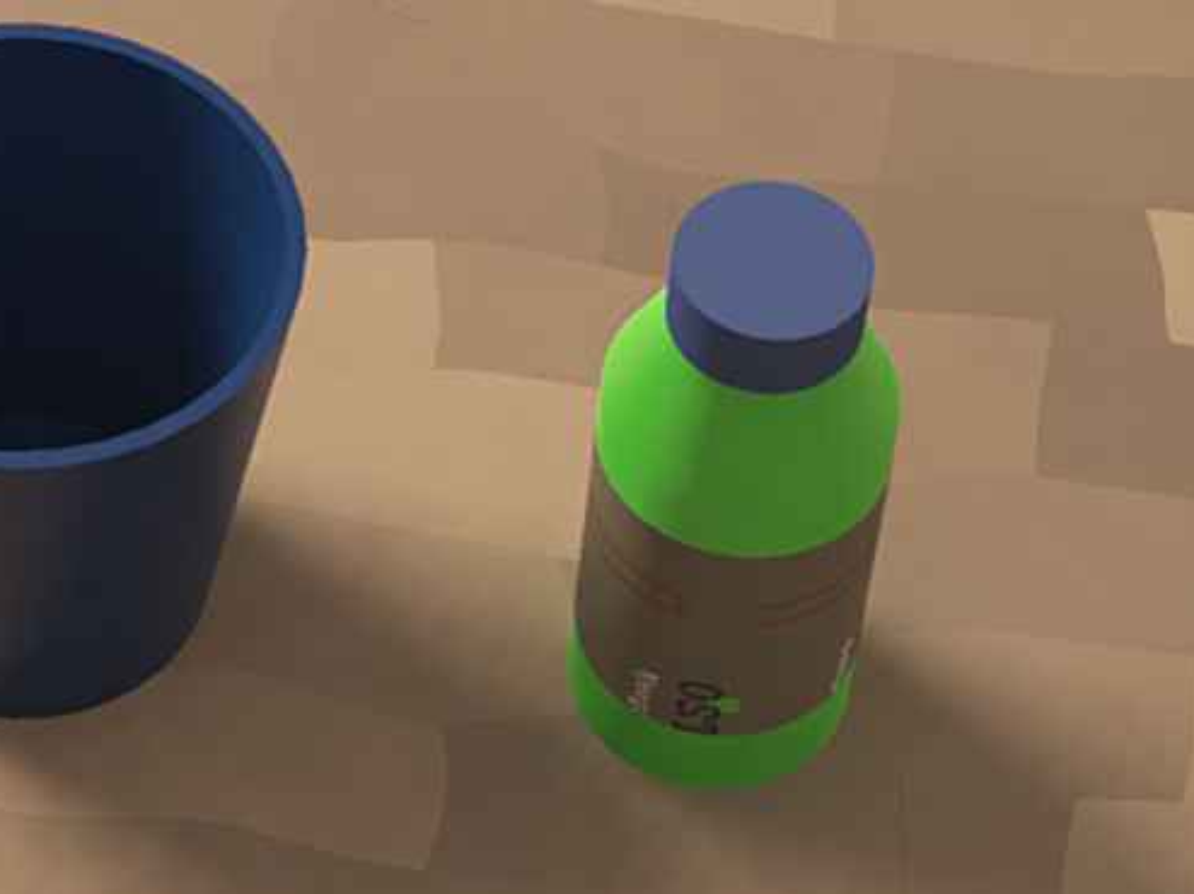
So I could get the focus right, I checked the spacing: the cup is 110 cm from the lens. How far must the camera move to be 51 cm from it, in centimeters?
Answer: 59 cm
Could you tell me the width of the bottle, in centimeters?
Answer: 5.3 cm
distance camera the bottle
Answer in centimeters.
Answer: 101.2 cm
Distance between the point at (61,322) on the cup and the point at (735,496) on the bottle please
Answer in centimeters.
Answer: 16 cm
